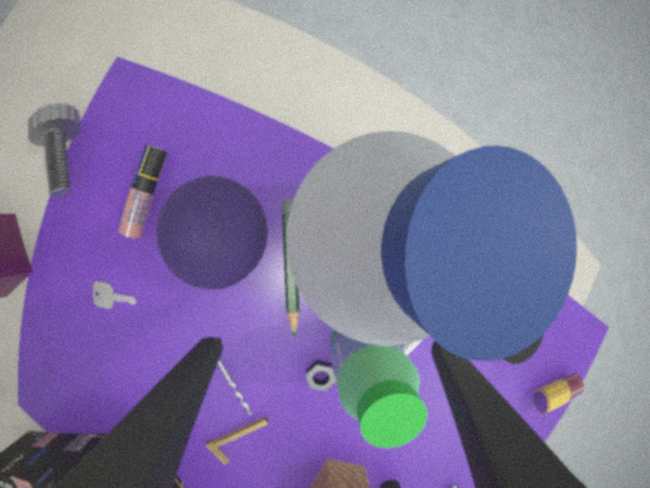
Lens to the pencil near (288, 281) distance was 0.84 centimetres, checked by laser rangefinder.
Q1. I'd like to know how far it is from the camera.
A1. I think there's been a mix-up: it looks like 20.4 centimetres, not 0.84 centimetres.

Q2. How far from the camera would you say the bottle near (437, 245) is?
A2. 3.7 centimetres

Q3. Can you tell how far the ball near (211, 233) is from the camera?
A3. 14.4 centimetres

